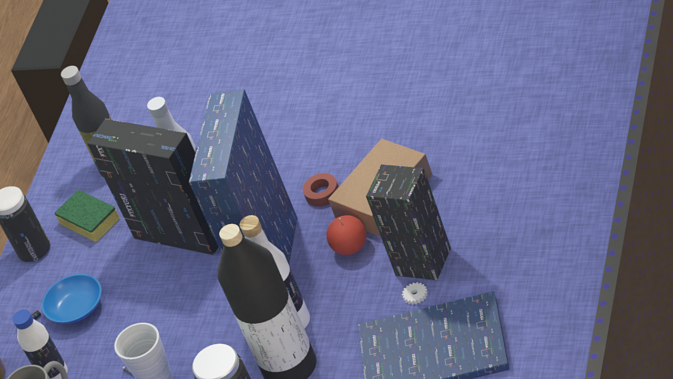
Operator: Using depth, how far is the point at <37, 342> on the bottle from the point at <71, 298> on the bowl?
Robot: 0.2 m
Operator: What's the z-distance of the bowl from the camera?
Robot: 3.45 m
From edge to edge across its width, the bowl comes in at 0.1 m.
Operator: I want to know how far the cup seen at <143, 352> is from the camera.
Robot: 3.18 m
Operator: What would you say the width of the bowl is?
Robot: 0.1 m
